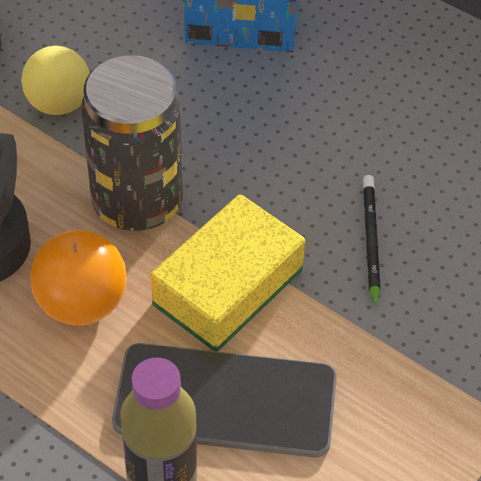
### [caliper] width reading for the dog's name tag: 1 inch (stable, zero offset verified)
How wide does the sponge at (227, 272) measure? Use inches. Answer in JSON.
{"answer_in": 3}

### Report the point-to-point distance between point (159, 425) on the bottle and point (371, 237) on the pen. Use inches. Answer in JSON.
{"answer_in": 11.8}

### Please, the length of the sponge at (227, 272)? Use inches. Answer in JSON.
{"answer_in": 4.3}

